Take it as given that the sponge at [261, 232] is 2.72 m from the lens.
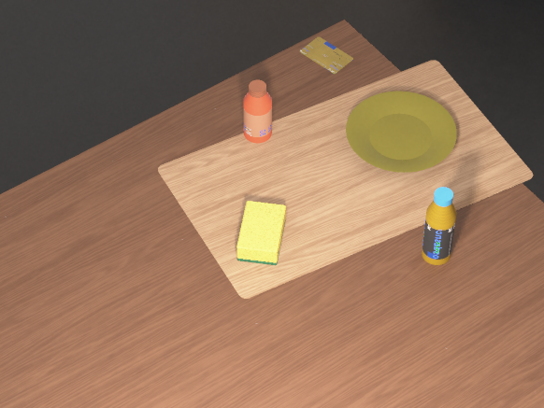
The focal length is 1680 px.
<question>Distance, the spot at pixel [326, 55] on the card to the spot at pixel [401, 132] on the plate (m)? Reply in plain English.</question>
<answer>I get 0.23 m.</answer>
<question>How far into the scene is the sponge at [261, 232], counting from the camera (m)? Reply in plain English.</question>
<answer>You said it's 2.72 m.</answer>
